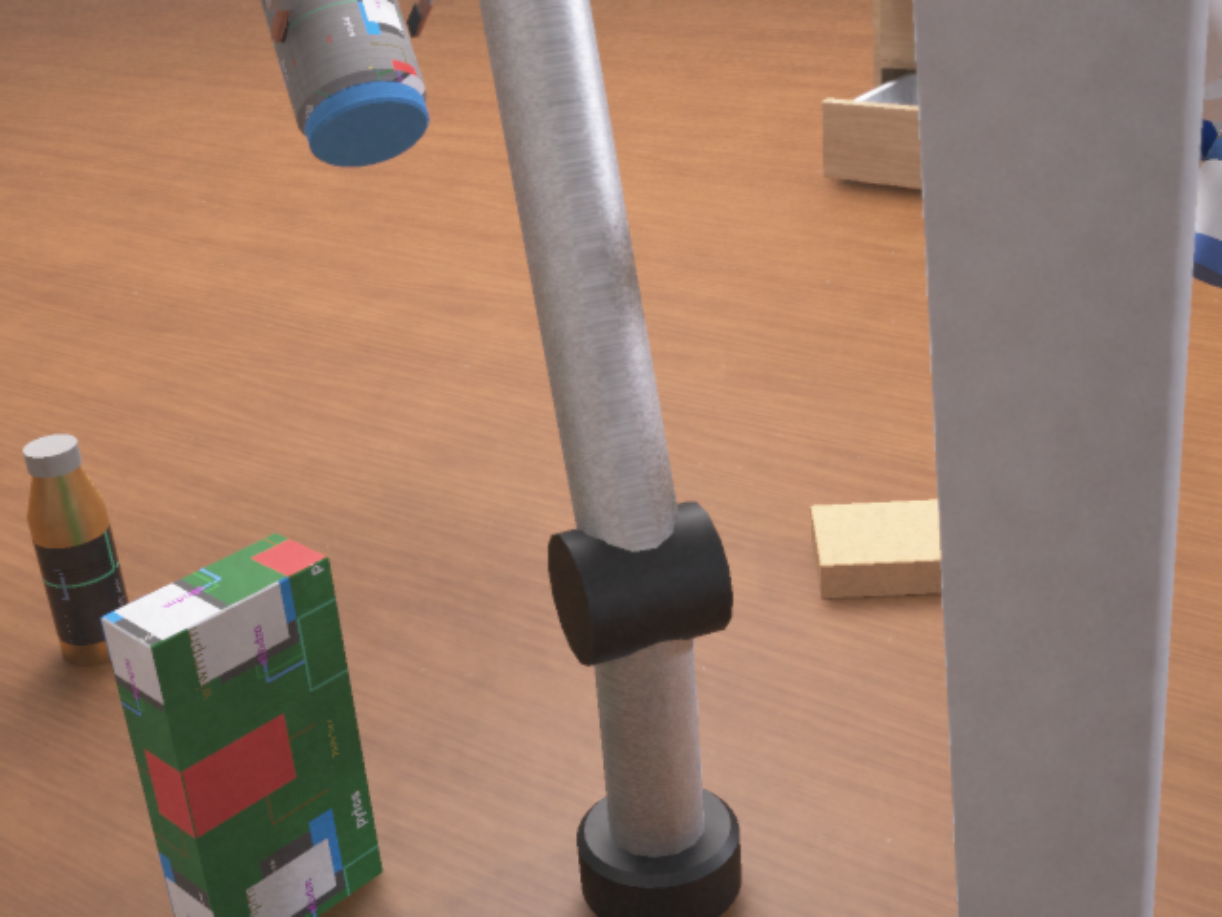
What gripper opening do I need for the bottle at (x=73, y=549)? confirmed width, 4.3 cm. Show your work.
Physical size = 4.3 cm (given)
There's nothing to calculate: the width is 4.3 cm.
